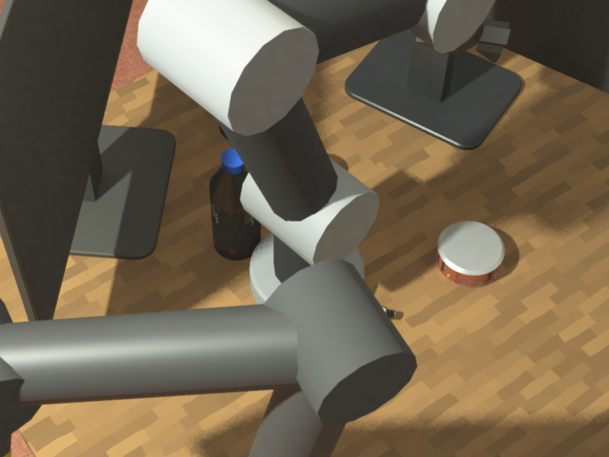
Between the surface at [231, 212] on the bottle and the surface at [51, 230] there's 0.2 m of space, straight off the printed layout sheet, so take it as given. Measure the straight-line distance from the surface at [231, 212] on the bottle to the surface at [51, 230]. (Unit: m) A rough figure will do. 0.2 m.
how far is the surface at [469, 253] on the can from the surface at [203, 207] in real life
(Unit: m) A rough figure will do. Around 0.3 m.
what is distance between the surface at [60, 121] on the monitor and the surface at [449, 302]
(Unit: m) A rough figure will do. Around 0.5 m.
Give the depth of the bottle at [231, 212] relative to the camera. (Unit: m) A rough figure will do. Around 1.2 m.
